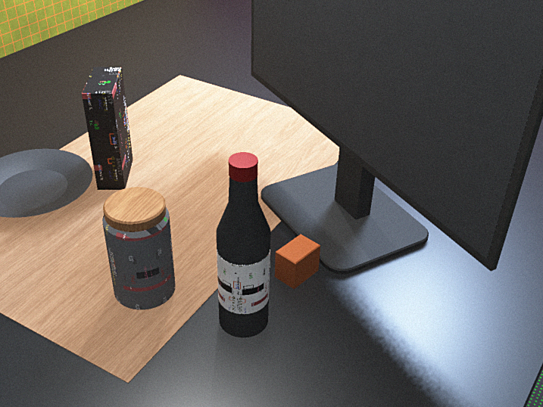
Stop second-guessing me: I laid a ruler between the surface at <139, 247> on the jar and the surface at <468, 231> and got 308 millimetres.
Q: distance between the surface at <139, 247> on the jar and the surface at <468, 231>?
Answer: 308 millimetres
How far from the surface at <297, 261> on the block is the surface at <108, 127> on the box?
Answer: roughly 290 millimetres
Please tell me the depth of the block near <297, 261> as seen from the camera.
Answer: roughly 691 millimetres
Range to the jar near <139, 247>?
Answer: roughly 625 millimetres
